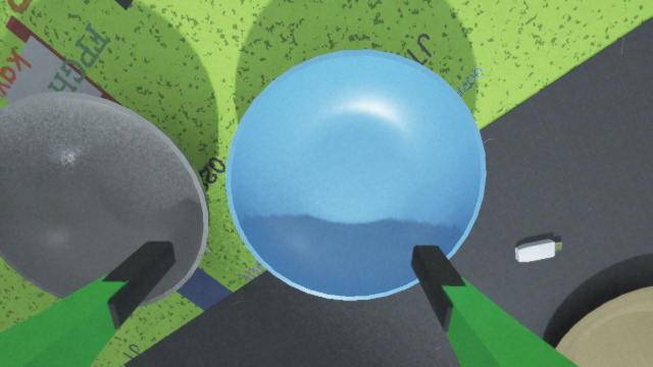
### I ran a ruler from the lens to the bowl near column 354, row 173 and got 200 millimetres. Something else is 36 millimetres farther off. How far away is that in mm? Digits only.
236

